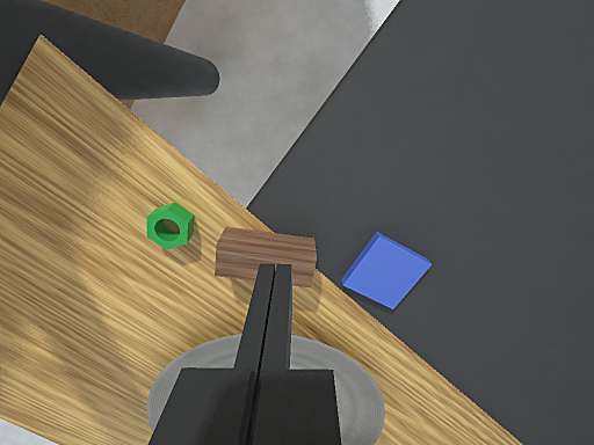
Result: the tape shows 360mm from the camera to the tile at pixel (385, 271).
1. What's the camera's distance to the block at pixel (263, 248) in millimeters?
313
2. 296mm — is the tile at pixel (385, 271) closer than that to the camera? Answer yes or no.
No.
